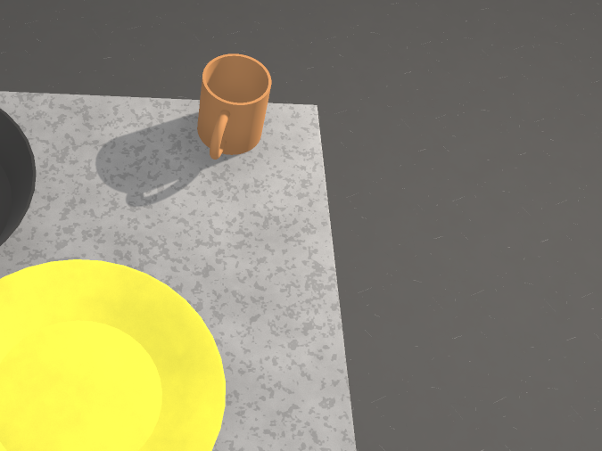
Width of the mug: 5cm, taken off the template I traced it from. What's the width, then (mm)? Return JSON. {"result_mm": 50}
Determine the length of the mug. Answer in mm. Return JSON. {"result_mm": 77}
